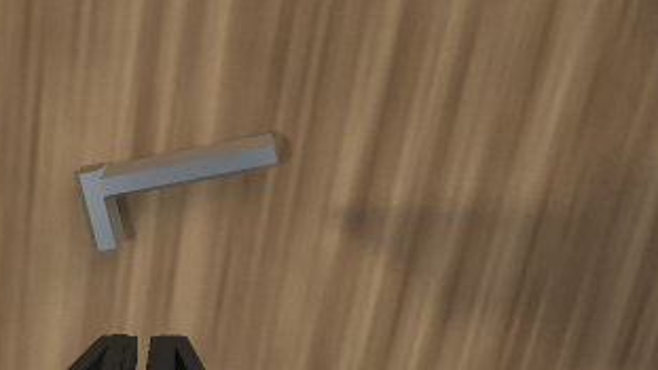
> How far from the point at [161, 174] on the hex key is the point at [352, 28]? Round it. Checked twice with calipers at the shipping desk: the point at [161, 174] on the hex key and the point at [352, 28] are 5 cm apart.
5 cm
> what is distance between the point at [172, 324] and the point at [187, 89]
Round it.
Around 6 cm
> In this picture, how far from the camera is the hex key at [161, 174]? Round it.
Around 15 cm
